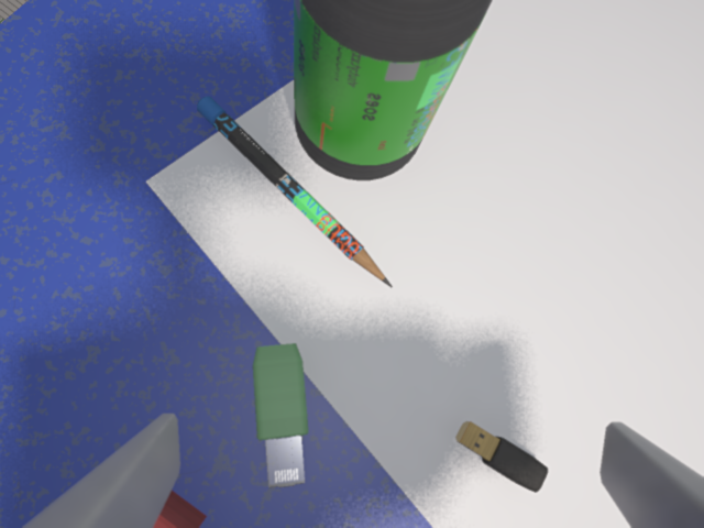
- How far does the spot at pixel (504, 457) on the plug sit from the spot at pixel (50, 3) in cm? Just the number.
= 24.7
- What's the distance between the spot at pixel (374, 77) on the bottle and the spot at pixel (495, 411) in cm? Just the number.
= 12.5
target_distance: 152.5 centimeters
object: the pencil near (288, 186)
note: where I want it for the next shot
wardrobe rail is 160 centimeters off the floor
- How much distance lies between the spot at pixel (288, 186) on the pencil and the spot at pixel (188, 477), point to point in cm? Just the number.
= 10.8
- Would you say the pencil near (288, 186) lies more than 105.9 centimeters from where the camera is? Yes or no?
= No.
